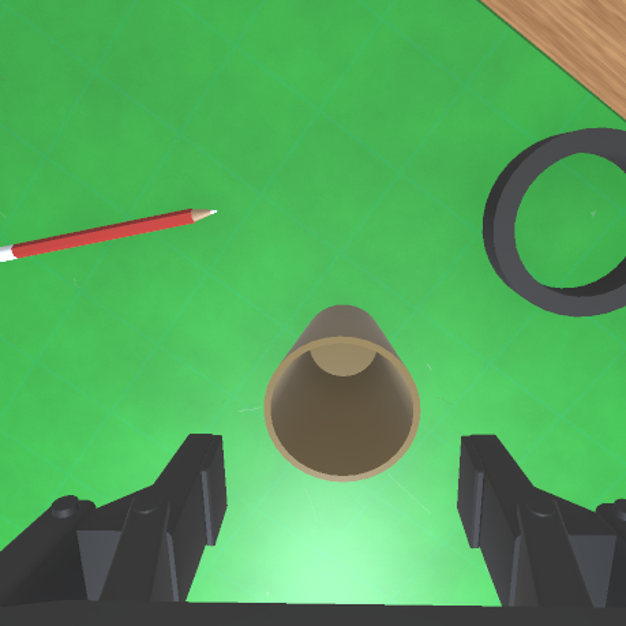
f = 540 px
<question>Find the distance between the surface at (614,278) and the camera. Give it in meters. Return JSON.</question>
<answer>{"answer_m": 0.299}</answer>
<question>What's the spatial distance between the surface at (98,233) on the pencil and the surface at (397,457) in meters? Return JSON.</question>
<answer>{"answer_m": 0.209}</answer>
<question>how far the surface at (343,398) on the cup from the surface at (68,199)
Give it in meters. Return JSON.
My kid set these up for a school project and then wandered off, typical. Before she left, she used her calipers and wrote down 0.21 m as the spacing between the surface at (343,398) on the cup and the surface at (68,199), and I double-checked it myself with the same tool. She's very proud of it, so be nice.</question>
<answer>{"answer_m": 0.21}</answer>
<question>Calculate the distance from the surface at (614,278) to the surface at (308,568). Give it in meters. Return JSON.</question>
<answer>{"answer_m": 0.283}</answer>
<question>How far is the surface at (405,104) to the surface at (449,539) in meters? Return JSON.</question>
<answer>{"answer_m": 0.291}</answer>
